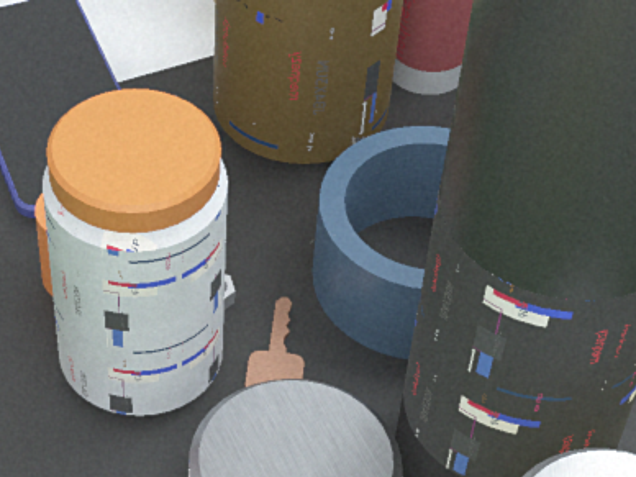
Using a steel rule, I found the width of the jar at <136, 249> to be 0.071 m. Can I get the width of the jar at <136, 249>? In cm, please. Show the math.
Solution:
Real size = 7.1 cm (your figure)
Answer: 7.1 cm
